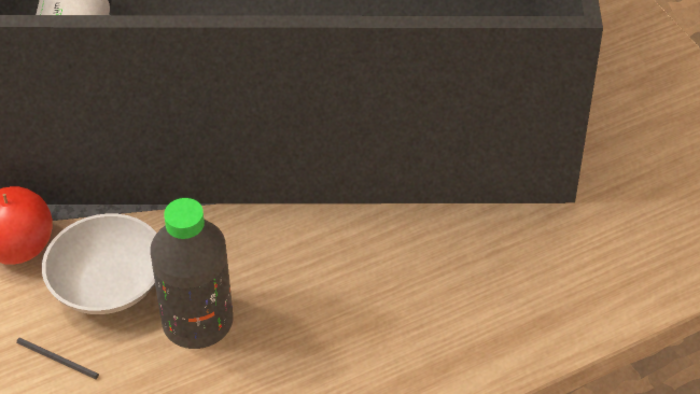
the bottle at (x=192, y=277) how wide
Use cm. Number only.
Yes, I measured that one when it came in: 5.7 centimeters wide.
5.7

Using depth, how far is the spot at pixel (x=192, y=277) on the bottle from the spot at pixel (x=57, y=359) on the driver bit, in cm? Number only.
14.8

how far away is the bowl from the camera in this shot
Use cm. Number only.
125.7

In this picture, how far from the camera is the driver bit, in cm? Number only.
118.7

